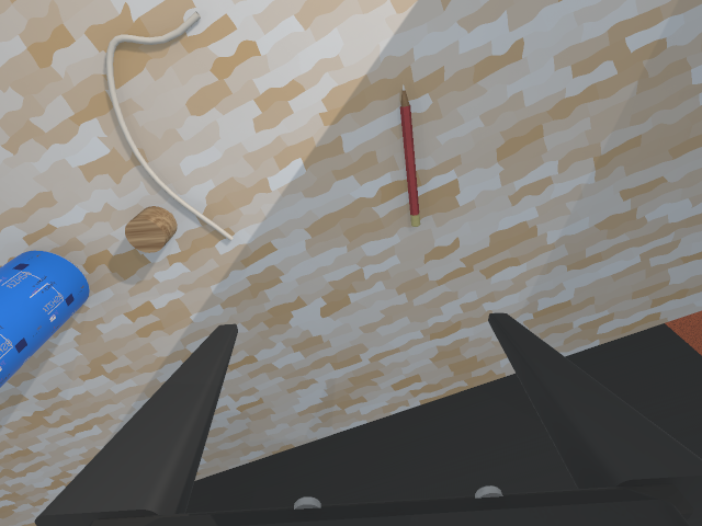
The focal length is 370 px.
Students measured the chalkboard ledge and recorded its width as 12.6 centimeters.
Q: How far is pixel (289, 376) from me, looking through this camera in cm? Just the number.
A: 42.2
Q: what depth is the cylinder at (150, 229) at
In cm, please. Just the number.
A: 29.6
